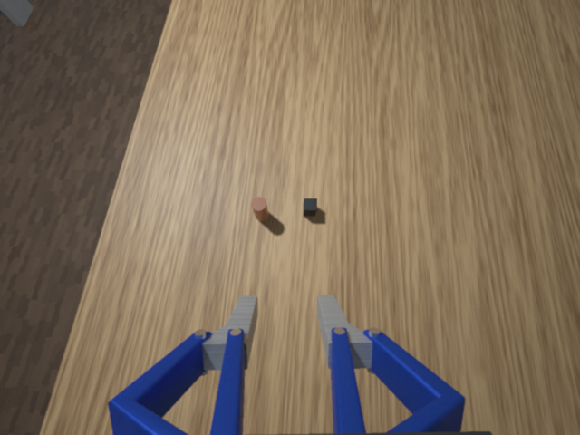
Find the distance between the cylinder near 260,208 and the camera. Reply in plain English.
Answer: It's 390mm away.
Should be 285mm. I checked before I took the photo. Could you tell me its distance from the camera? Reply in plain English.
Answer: 285mm from the camera.
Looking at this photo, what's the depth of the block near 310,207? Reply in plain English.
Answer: Depth: 303mm.
